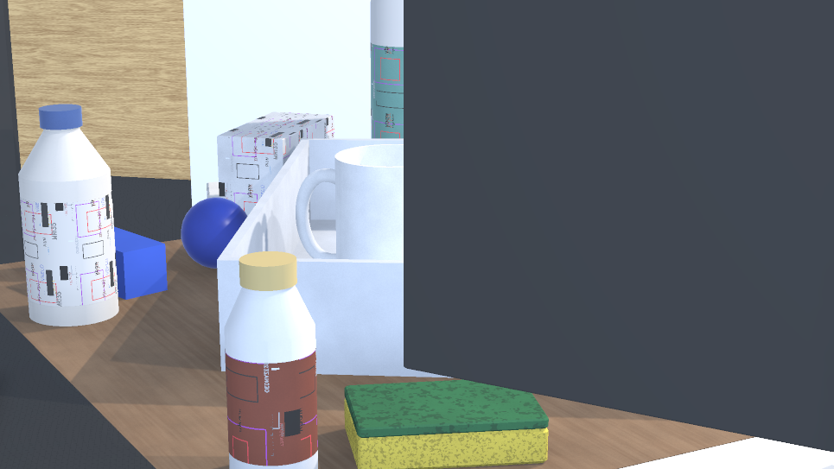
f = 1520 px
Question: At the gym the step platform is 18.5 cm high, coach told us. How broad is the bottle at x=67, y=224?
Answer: 6.4 cm

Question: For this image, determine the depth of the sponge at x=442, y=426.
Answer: 81.6 cm

